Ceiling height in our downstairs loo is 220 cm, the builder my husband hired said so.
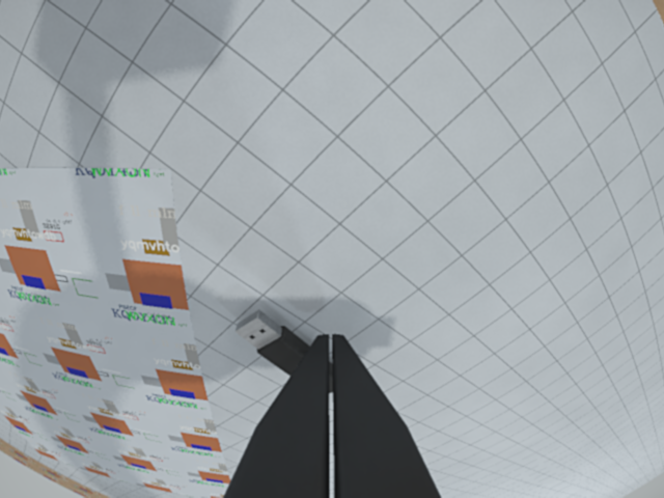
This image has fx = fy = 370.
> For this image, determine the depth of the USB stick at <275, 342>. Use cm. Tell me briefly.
About 12.8 cm from the camera.
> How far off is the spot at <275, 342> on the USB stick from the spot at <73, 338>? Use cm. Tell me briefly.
~10.2 cm
